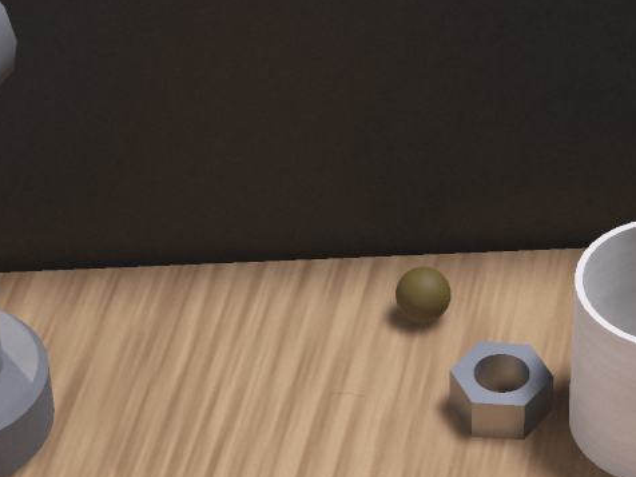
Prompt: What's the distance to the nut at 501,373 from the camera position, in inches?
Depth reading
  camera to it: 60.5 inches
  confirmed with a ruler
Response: The camera is separated from the nut at 501,373 by 60.5 inches.

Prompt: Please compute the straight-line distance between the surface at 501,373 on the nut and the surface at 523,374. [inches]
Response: The vector from the surface at 501,373 on the nut to the surface at 523,374 has a length of 0.6 inches.

